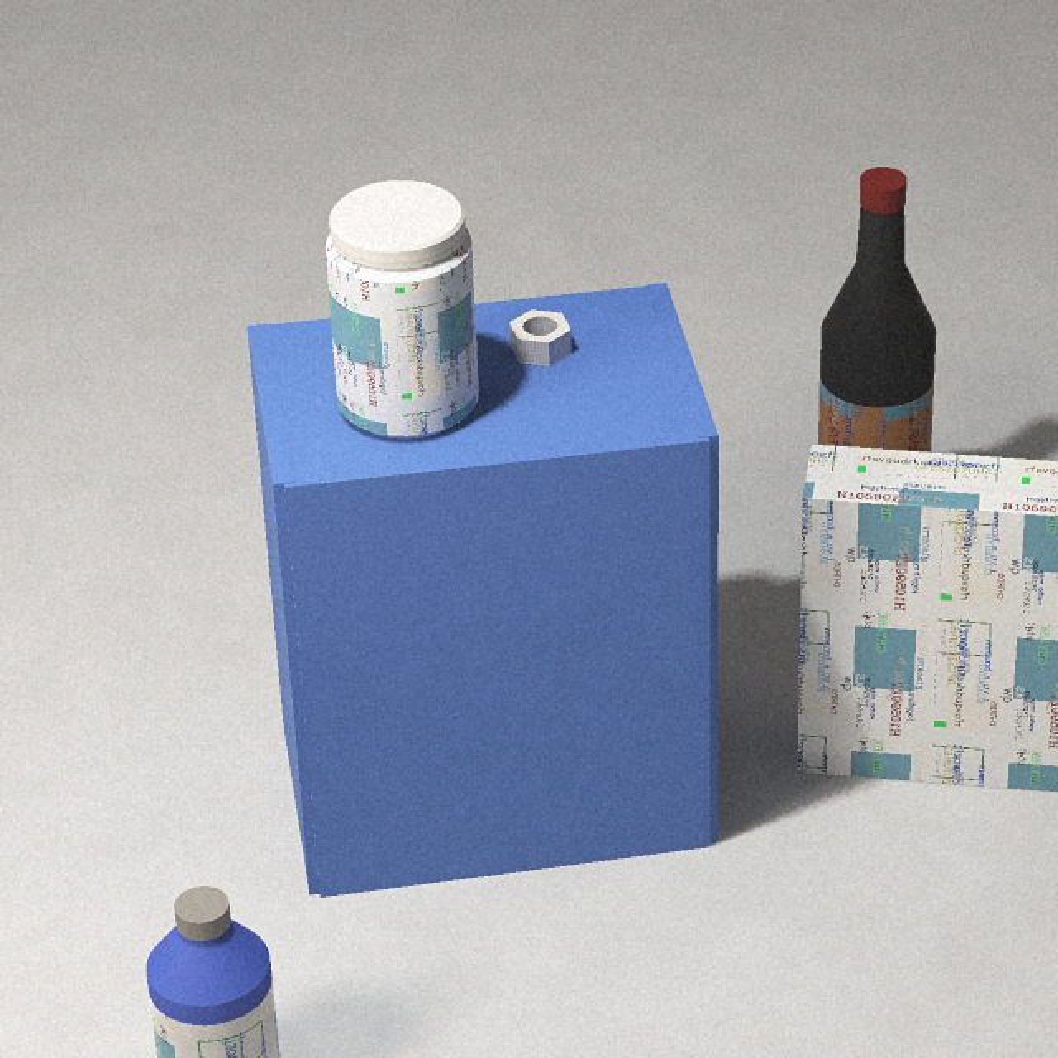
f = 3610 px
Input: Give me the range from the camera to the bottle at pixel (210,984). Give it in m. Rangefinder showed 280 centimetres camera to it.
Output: 2.8 metres
